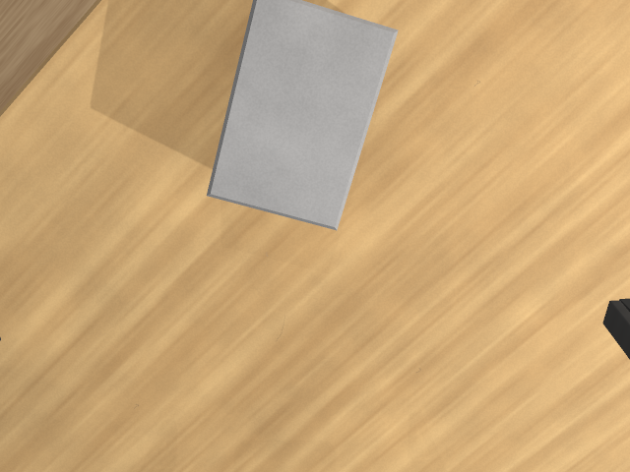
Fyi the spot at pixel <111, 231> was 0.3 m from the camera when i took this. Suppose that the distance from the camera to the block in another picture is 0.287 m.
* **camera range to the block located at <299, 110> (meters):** 0.232
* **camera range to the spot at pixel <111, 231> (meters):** 0.3
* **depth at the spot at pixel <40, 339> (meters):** 0.316
